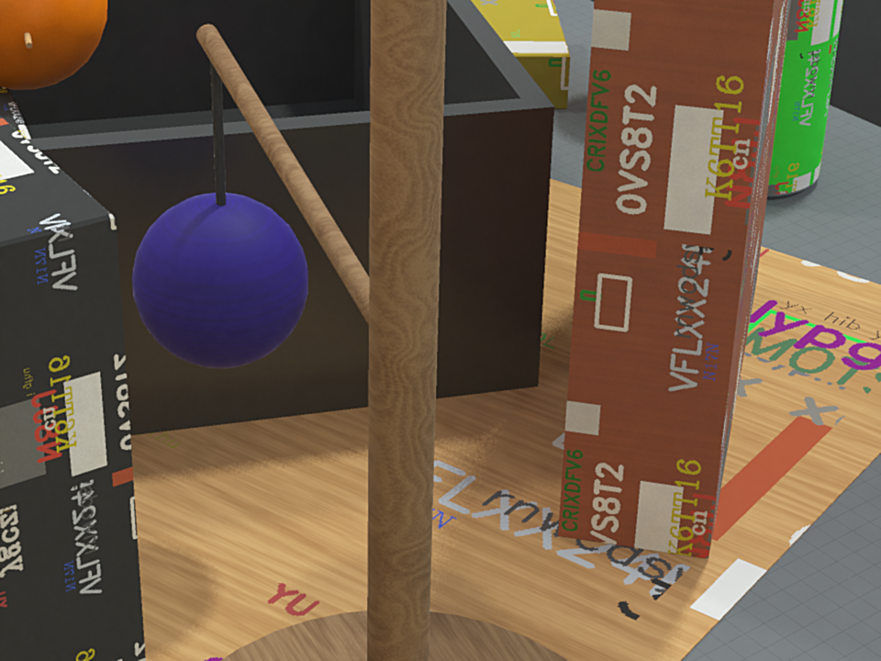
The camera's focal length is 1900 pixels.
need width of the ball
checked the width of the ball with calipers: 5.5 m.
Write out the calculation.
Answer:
5.5 m can't be right, so I'll go by the picture.
Distance ≈ 60.4 cm
Endpoints: (132, 280), (307, 280)
Size in the image = 307 − 132 = 175 px
Real size = distance × size in the image ÷ focal length = 60.4 × 175 ÷ 1900 = 5.6 cm
